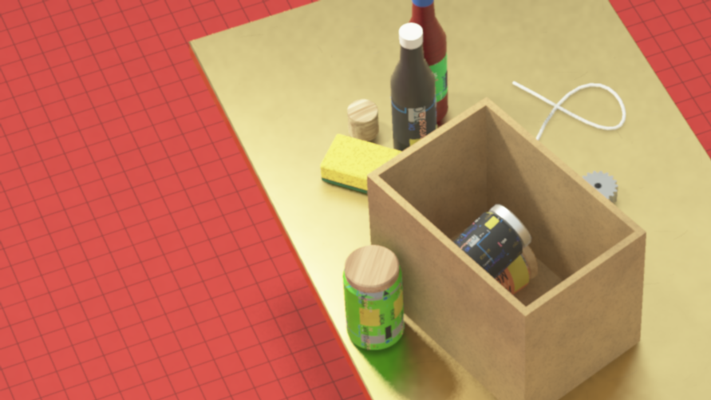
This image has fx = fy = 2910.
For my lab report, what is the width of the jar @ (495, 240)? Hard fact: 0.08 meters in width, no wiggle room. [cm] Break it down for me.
Actual size = 8.0 cm (from the question)
There's nothing to calculate: the width is 8.0 cm.
